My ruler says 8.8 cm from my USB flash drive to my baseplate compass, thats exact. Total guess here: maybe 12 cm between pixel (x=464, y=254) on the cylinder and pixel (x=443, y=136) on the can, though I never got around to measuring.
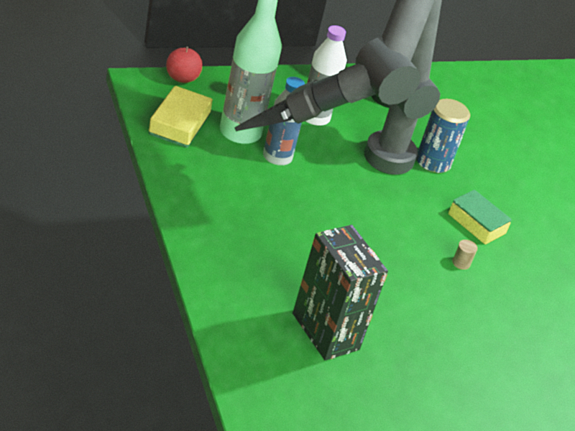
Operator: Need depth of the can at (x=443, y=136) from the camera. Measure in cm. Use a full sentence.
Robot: The distance from the camera to the can at (x=443, y=136) is 189 cm.
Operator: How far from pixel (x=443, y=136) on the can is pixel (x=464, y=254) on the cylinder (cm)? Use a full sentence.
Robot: The vector from pixel (x=464, y=254) on the cylinder to pixel (x=443, y=136) on the can has a length of 25 cm.
